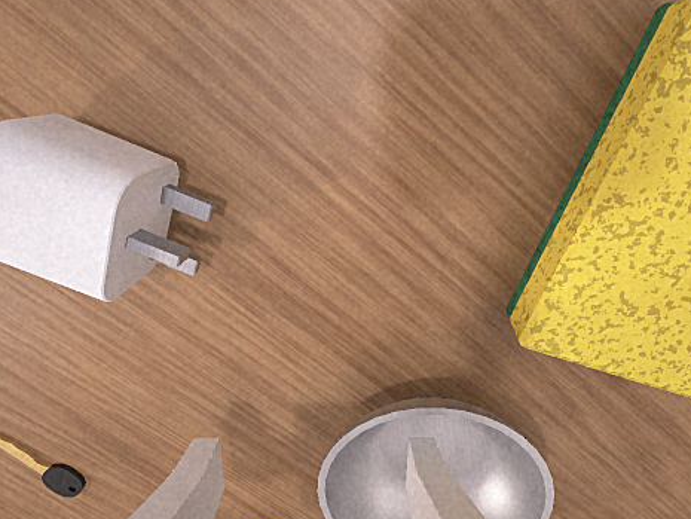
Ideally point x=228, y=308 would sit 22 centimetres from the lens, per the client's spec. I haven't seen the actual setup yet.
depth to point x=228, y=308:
19 centimetres
